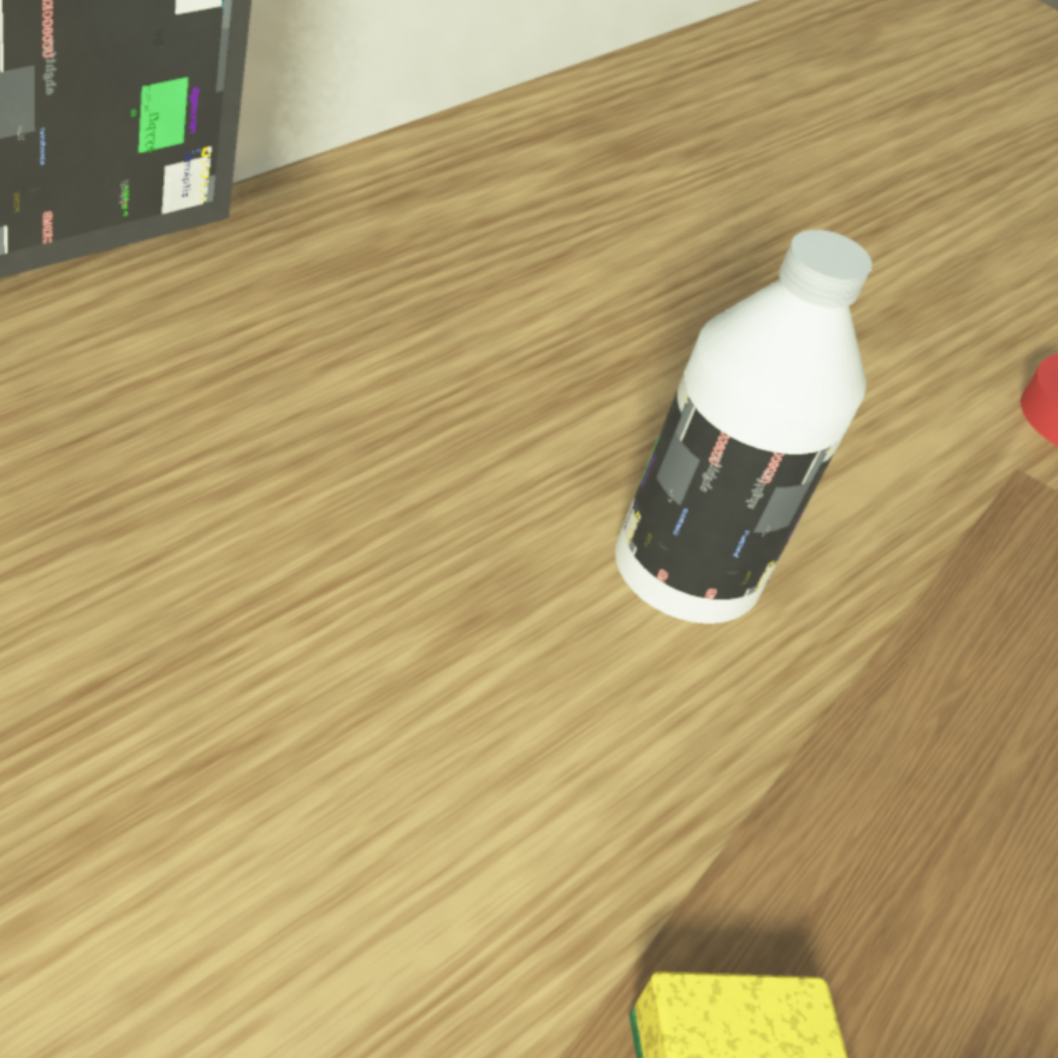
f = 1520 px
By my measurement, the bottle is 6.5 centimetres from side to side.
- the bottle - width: 6.5 centimetres.
